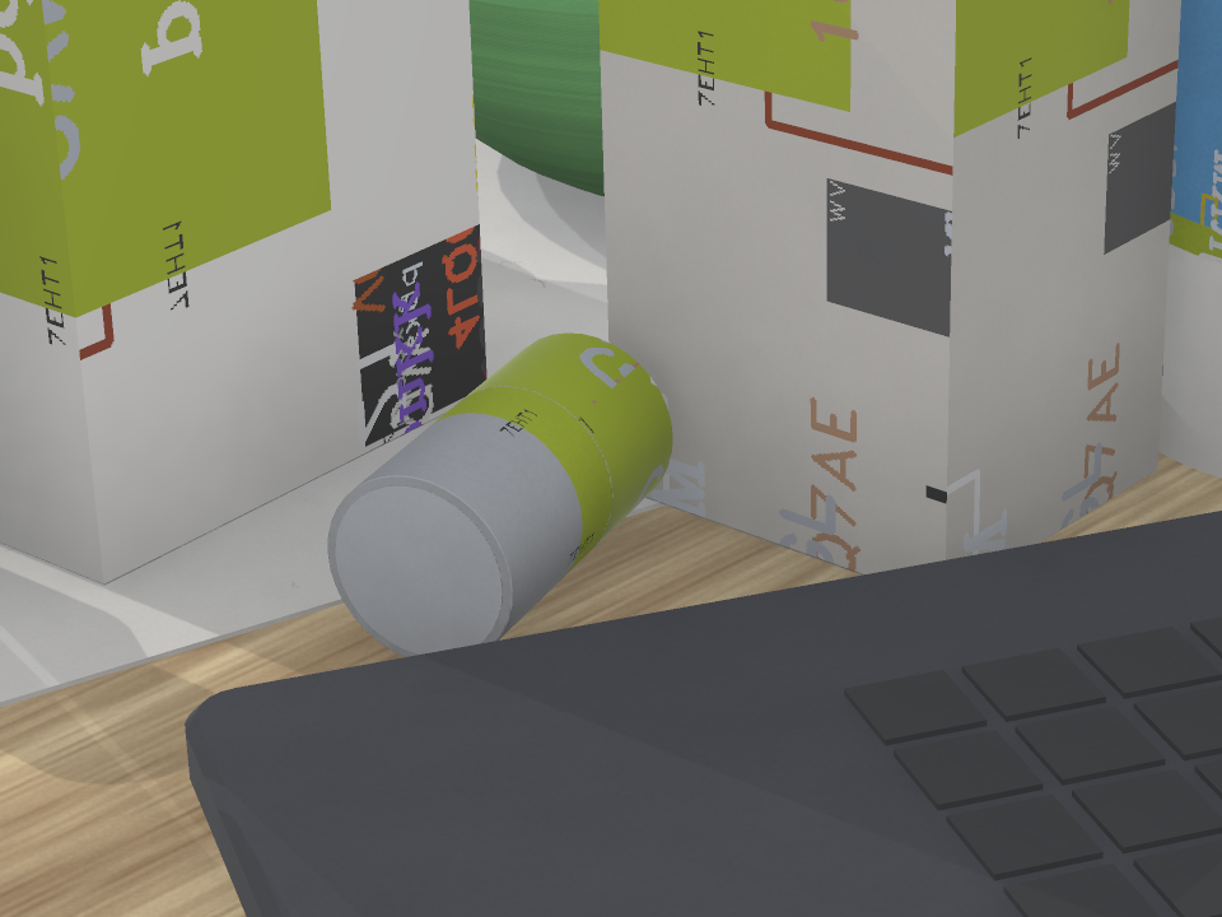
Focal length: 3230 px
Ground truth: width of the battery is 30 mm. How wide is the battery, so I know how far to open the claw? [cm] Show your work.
Actual size = 3.0 cm (given)
No estimate is needed, so the answer is 3.0 cm.
